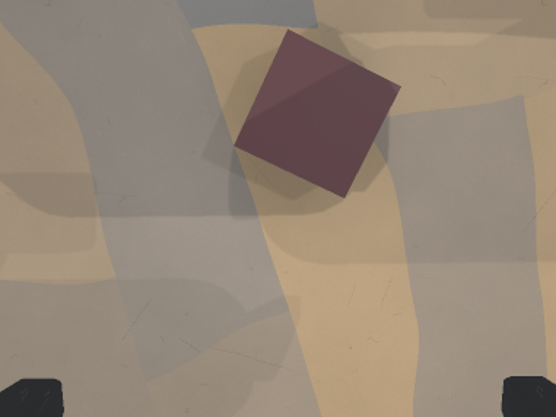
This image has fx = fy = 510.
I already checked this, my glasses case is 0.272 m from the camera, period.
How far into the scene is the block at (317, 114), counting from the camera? Roughly 0.153 m
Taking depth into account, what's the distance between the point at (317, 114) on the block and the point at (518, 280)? Roughly 0.114 m
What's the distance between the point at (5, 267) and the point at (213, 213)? Roughly 0.083 m
